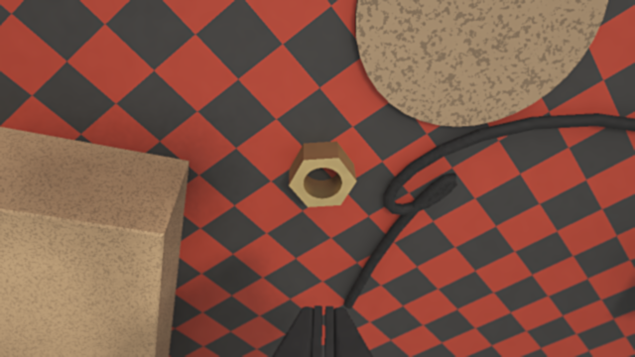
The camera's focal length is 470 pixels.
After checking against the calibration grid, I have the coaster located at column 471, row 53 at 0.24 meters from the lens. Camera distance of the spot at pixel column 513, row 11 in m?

0.228 meters

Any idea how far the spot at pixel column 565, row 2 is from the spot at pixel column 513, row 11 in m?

0.024 meters

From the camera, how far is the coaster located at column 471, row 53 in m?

0.24 meters

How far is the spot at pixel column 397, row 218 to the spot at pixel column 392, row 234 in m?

0.011 meters

